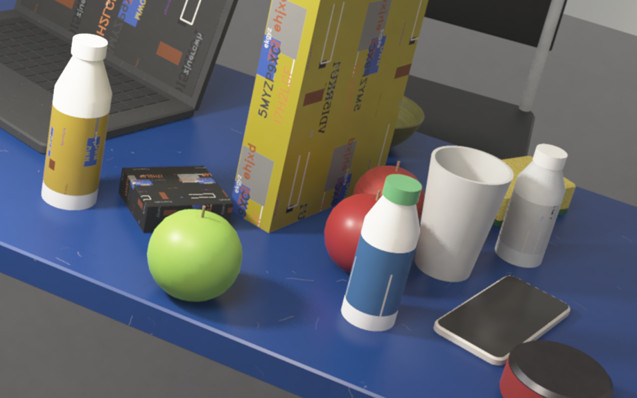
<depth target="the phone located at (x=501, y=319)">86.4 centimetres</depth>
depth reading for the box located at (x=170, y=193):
89.2 centimetres
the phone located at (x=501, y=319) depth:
86.4 centimetres
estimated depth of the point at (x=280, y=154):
89.1 centimetres
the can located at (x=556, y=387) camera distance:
75.9 centimetres
